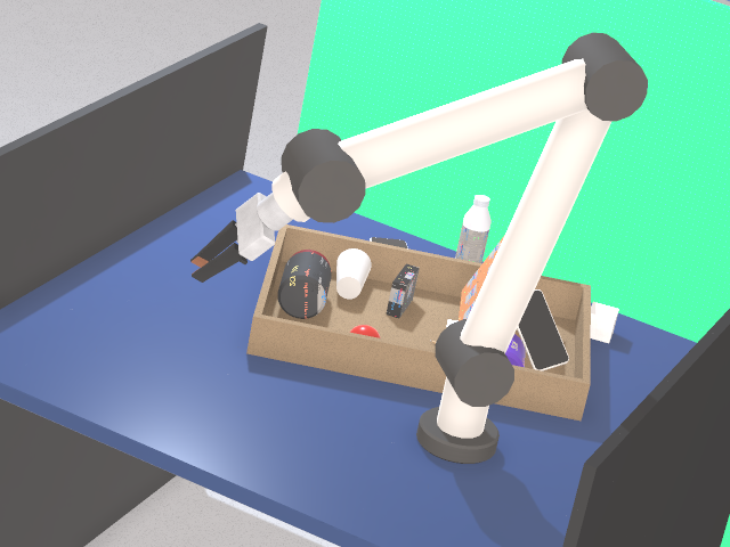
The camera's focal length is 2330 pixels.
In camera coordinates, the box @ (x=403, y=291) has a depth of 4.29 meters.
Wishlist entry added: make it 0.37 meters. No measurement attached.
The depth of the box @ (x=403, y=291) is 4.29 meters.
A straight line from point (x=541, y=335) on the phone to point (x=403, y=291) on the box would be 0.3 meters long.
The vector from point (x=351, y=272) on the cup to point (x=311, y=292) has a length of 0.13 meters.
